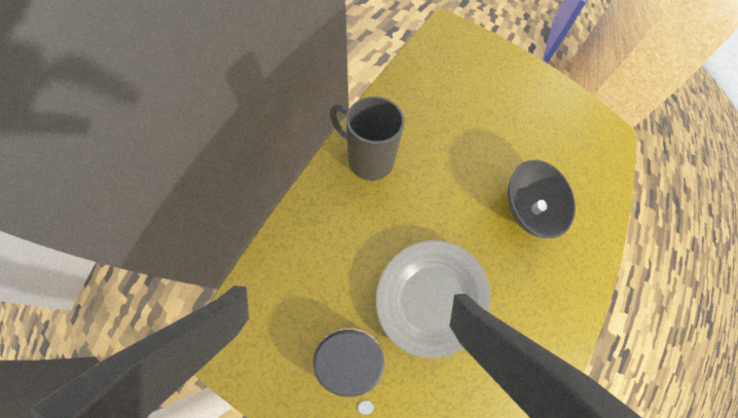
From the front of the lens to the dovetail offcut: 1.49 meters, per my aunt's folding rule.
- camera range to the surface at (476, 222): 0.42 meters.
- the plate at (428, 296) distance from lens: 0.38 meters.
